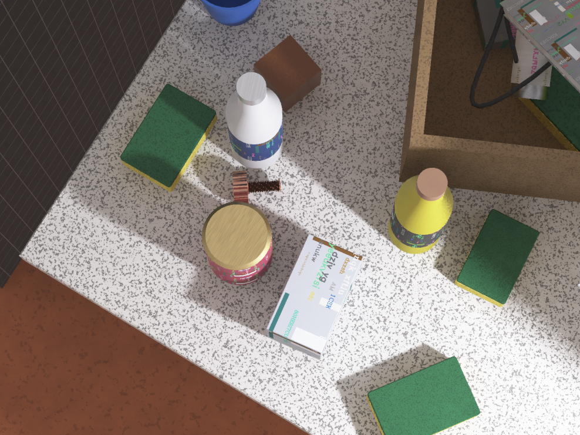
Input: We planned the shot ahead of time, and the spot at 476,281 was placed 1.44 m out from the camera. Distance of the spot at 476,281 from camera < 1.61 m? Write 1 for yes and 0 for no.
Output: 1
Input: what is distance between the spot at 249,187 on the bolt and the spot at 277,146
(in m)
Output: 0.05
